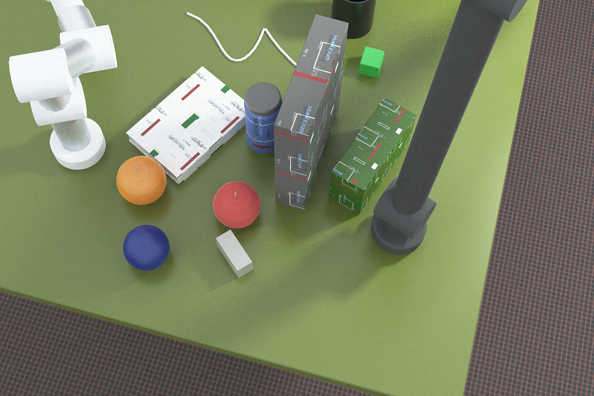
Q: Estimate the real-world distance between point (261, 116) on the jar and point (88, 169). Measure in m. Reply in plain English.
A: About 0.33 meters, straight-line.
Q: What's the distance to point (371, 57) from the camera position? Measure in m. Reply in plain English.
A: The camera is 1.53 meters from point (371, 57).
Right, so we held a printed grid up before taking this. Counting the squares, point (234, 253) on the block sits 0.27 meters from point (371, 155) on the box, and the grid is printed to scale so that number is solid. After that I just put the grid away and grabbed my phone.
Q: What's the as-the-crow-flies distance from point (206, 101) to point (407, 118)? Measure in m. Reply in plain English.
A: It comes to 0.35 meters.
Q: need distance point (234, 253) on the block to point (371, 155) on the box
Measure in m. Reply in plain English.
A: It comes to 0.27 meters.
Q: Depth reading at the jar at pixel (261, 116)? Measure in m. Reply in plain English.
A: 1.35 meters from the camera.
